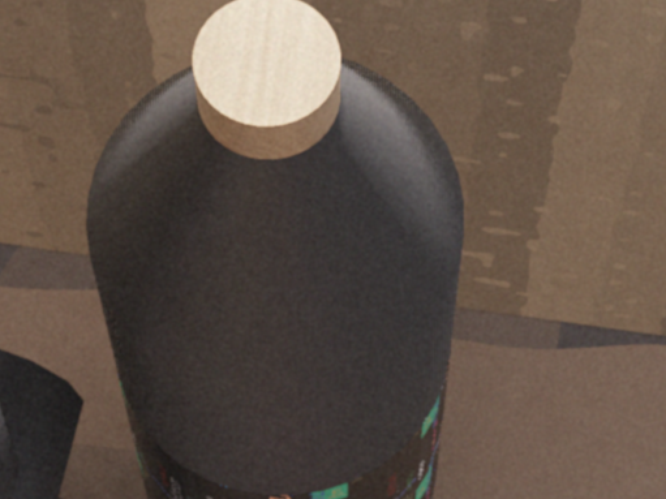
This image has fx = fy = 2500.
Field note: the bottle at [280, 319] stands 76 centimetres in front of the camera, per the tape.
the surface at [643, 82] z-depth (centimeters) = 154.2
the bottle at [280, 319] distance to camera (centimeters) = 76
